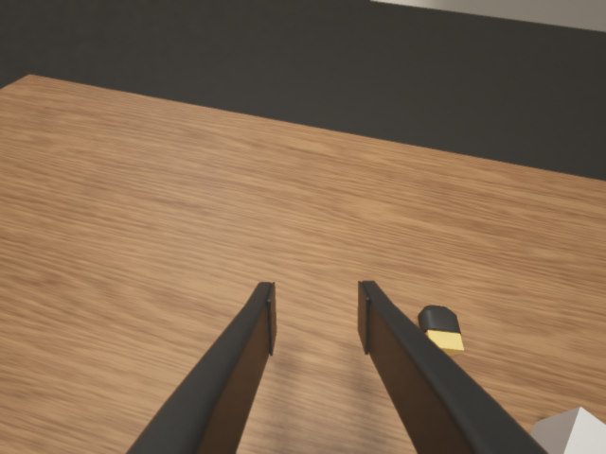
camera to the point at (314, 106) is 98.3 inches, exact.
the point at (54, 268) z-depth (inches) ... 11.9
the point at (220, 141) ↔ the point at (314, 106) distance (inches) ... 87.1
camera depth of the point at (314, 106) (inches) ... 98.3
